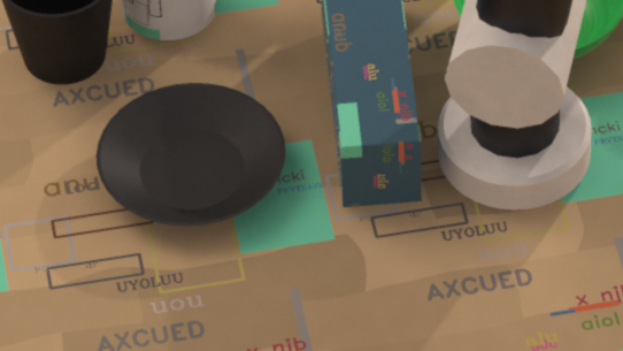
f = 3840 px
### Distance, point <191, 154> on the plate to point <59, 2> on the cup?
approx 0.18 metres

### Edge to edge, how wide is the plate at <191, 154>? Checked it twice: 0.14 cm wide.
0.14 cm can't be right. It looks like about 0.14 metres.

